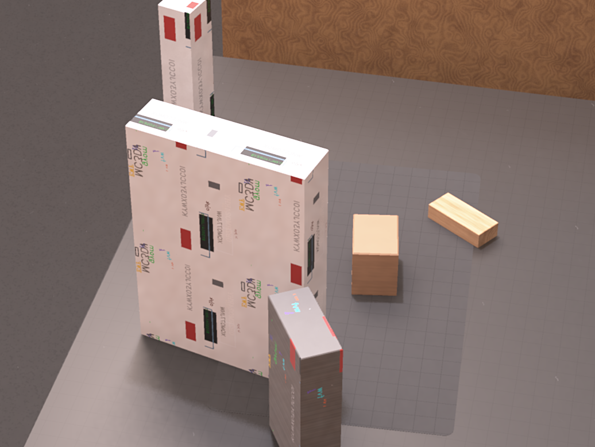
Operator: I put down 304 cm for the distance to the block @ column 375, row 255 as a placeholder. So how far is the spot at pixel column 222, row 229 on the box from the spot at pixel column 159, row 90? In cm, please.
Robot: Approximately 163 cm
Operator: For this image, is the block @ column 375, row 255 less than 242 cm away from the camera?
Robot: Yes
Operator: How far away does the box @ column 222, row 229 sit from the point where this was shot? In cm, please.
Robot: Approximately 158 cm
